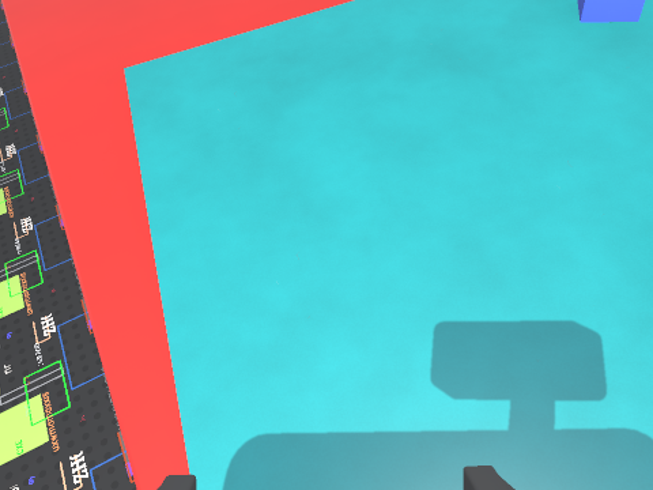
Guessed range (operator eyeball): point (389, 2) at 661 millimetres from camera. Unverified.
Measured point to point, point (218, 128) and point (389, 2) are 175 millimetres apart.
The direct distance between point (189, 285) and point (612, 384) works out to 192 millimetres.
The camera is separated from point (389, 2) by 431 millimetres.
